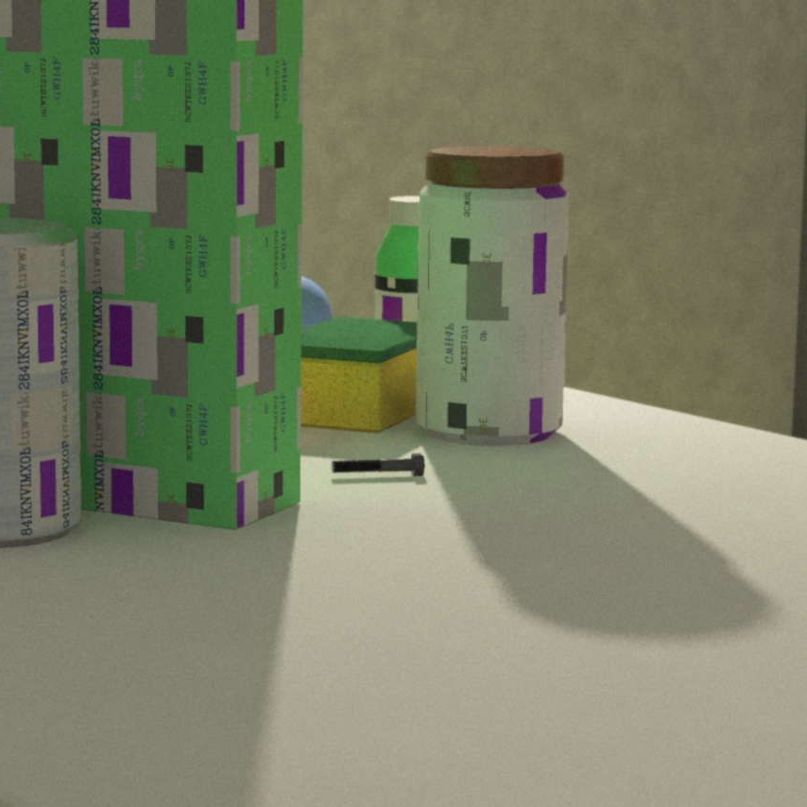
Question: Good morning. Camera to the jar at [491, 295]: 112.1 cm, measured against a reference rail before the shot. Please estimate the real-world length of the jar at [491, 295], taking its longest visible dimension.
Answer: 14.5 cm

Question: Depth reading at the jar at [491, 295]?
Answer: 112.1 cm

